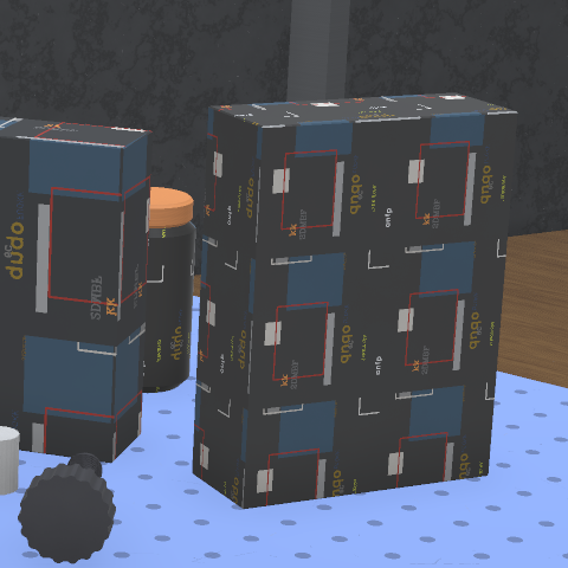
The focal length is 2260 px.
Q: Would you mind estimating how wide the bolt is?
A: Maybe 5 cm.
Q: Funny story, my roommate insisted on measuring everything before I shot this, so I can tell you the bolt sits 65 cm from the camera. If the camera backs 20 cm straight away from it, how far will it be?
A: That would be 85 cm.
